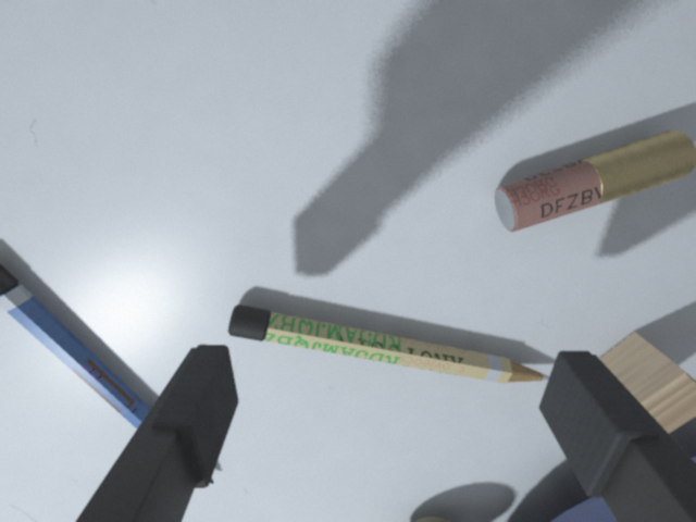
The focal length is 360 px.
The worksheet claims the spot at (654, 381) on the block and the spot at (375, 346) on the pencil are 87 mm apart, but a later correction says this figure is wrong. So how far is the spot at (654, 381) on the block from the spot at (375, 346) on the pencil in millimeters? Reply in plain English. They're about 99 mm apart.
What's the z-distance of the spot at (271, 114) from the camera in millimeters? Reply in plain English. Roughly 98 mm.
